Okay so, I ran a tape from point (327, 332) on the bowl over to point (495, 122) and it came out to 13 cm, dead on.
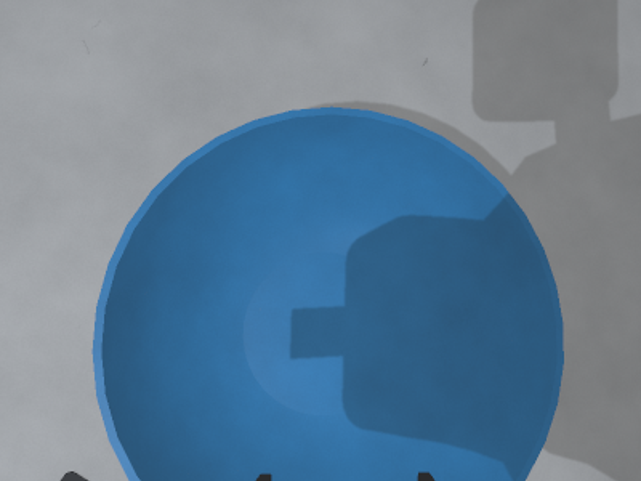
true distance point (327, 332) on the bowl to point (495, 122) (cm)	13
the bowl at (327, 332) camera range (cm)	27
